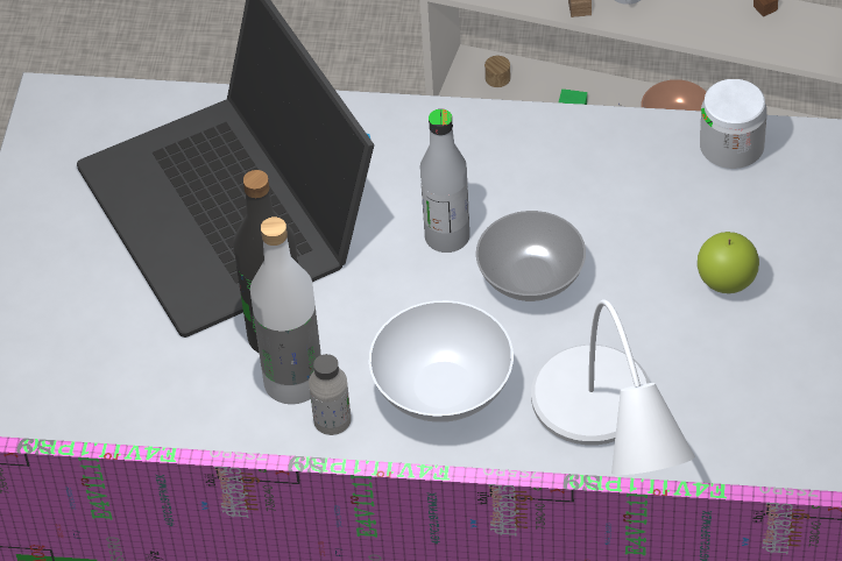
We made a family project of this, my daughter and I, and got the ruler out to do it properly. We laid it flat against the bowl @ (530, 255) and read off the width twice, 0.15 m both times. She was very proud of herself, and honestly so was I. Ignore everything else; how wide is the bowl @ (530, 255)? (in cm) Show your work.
Actual size ≈ 15.0 cm (given)
Answer: 15.0 cm
